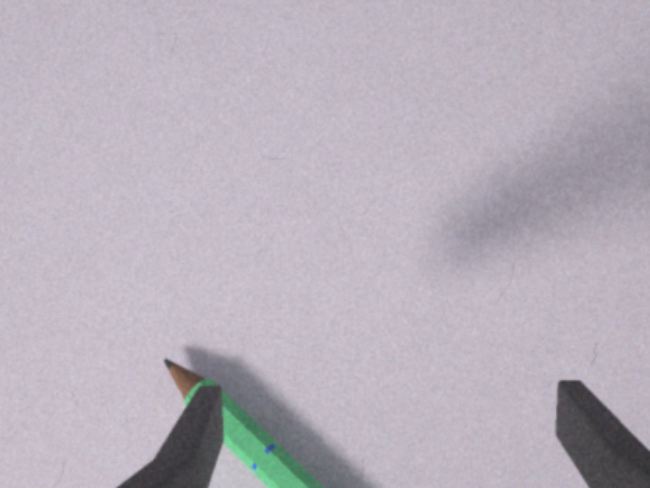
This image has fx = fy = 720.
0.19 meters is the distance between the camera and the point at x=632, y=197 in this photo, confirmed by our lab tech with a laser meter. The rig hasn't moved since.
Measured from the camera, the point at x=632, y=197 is 0.19 meters away.
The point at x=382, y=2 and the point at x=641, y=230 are 0.102 meters apart.
